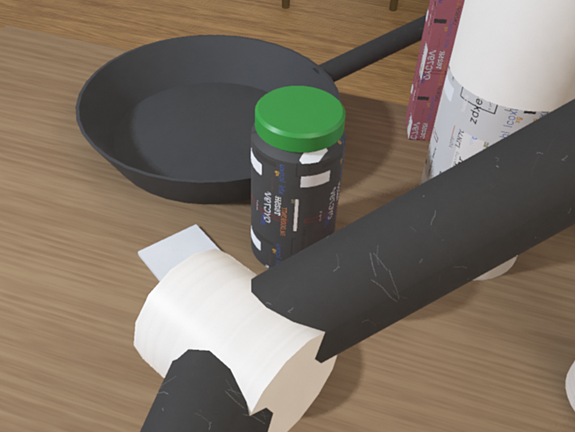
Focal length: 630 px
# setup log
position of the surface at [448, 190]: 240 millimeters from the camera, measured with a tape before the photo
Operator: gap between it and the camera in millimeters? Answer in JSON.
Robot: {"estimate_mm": 240}
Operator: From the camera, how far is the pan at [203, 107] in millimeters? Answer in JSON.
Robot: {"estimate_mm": 691}
